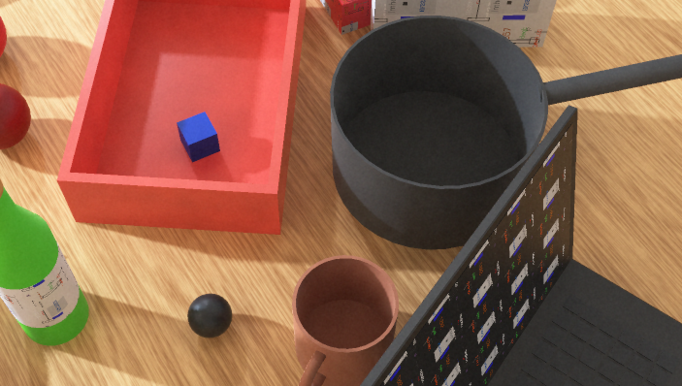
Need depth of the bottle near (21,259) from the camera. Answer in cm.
71 cm
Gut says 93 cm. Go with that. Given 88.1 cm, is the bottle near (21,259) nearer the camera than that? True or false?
true
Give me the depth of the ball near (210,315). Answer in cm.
80.9 cm
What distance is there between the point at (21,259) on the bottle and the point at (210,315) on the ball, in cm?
17.3 cm
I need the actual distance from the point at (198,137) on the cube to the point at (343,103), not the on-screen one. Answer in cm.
14.8 cm
